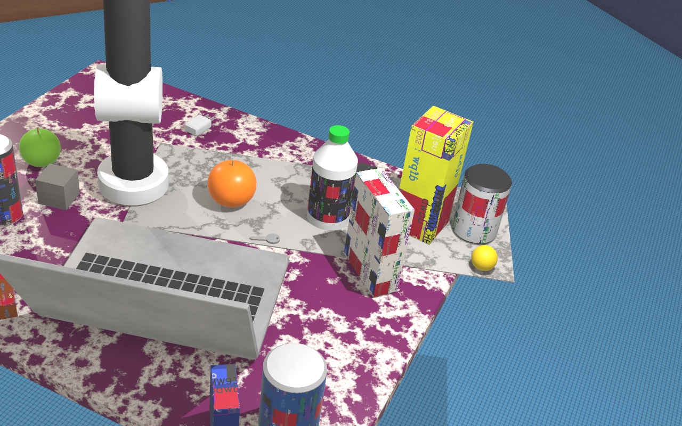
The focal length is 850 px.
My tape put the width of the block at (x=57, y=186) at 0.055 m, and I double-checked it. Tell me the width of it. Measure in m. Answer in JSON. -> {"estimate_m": 0.055}
